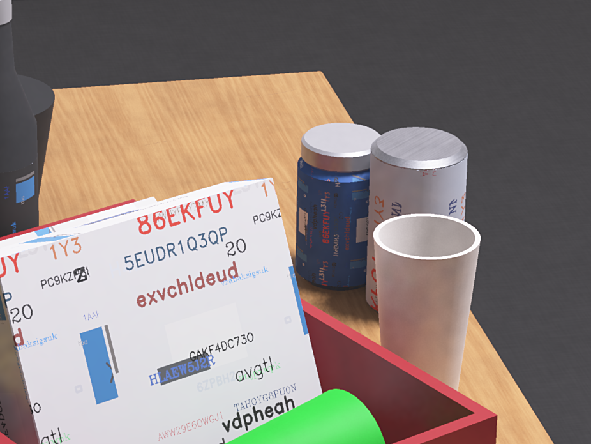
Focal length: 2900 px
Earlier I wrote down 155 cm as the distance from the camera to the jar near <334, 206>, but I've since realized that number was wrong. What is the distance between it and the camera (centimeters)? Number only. 201
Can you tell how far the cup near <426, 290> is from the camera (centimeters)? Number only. 183
